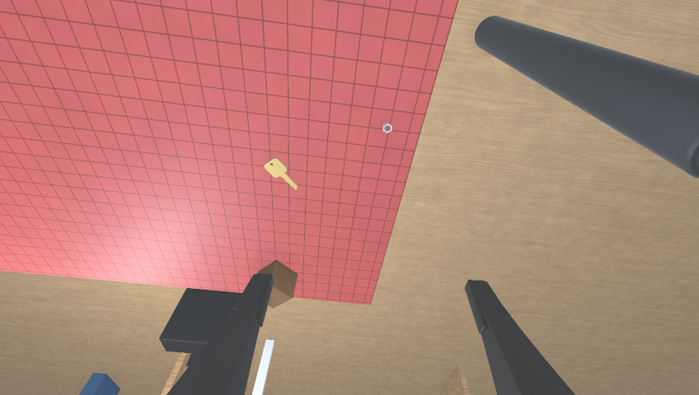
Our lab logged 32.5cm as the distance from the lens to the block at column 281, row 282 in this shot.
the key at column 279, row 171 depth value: 26.2cm
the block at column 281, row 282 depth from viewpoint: 32.5cm
